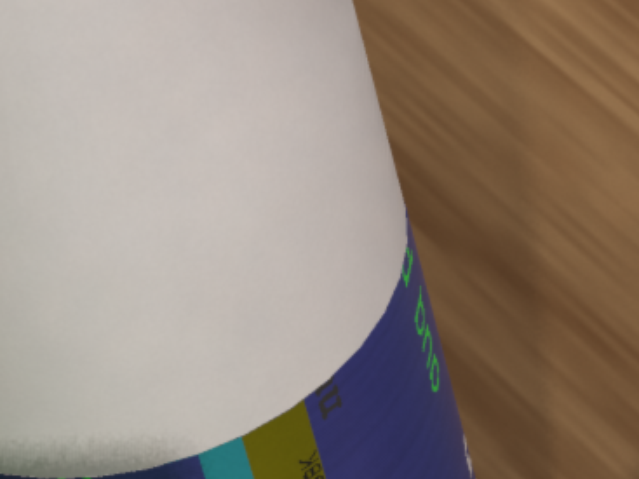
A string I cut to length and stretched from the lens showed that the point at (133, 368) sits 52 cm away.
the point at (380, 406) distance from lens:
54.2 cm
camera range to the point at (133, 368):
52 cm
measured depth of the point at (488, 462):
68.9 cm
